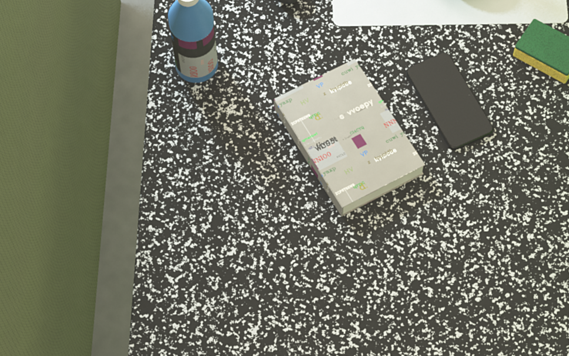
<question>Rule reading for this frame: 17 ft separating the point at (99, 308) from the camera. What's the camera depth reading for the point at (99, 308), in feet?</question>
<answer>17</answer>
